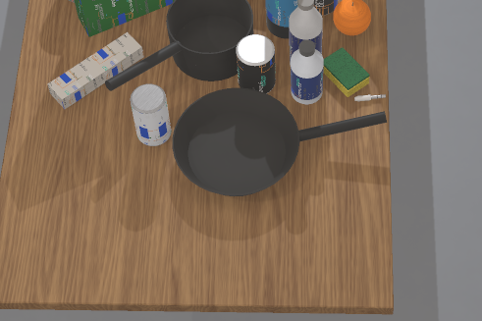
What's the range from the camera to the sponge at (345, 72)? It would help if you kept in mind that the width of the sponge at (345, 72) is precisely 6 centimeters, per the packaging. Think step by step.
Actual size = 6.0 cm (given)
Endpoints: (334, 82), (355, 61)
Size in the image = √((355 − 334)² + (82 − 61)²) = 30 px
Focal length ≈ 1290 px
Depth = focal length × actual size ÷ size in the image = 1290 × 6.0 ÷ 30 = 258.0 cm
